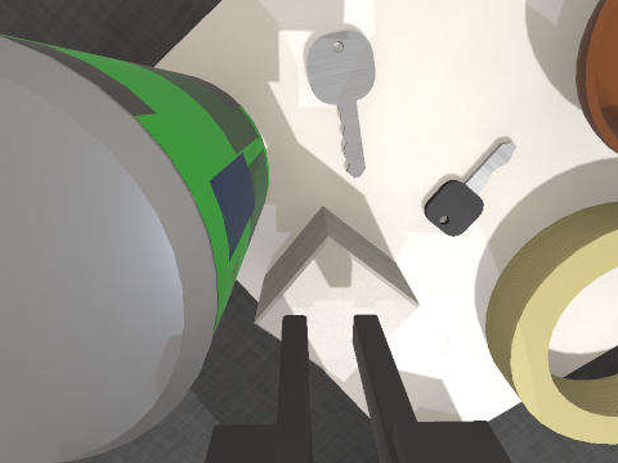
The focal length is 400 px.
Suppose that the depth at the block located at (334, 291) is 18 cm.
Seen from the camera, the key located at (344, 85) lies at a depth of 20 cm.
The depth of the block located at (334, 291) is 18 cm.
